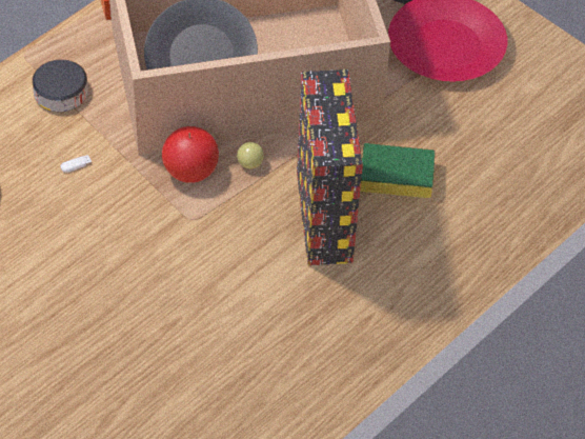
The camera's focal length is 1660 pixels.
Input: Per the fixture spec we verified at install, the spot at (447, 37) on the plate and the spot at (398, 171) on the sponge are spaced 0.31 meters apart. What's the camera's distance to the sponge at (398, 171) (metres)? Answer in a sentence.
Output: The camera is separated from the sponge at (398, 171) by 2.43 meters.
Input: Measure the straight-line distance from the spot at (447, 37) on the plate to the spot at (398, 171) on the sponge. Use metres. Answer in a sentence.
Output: The direct distance between the spot at (447, 37) on the plate and the spot at (398, 171) on the sponge works out to 0.31 meters.
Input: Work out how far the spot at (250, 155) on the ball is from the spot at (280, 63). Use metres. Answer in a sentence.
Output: The Euclidean distance from the spot at (250, 155) on the ball to the spot at (280, 63) measures 0.15 meters.
